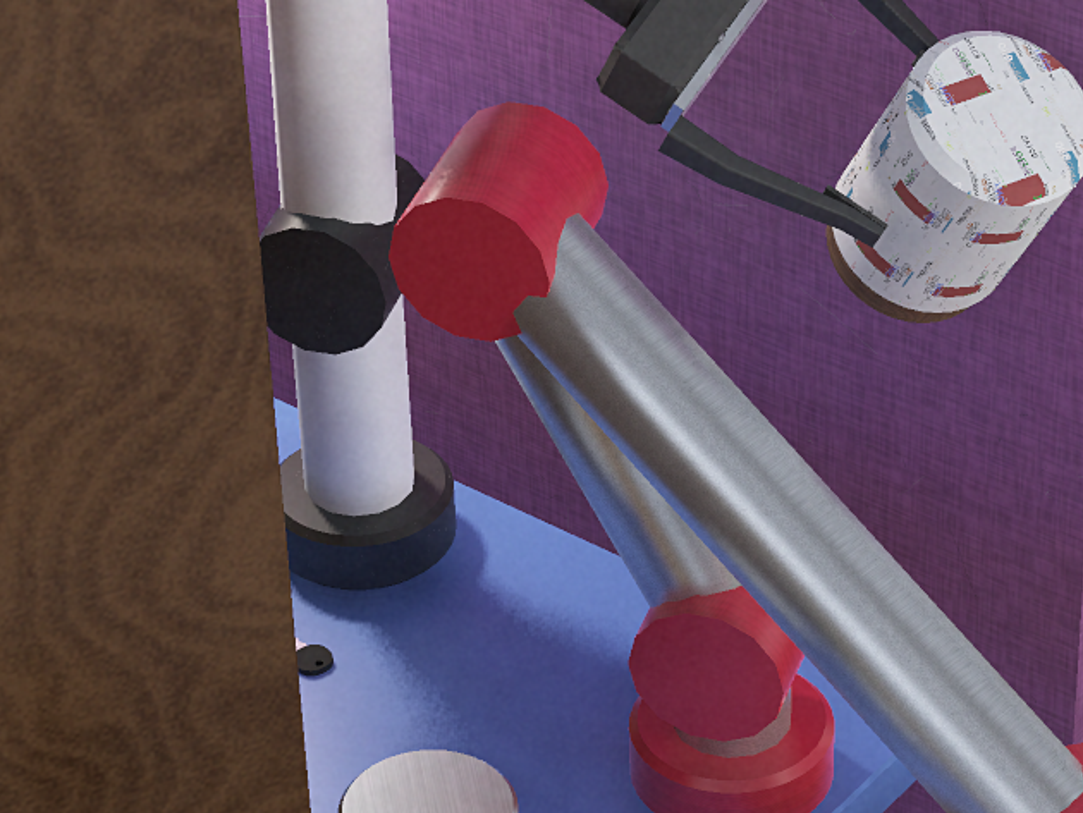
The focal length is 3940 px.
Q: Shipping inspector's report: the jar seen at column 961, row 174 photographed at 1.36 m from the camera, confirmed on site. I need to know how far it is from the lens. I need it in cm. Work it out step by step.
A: Depth: about 136.0 cm (as stated)
So the depth is 136.0 cm.
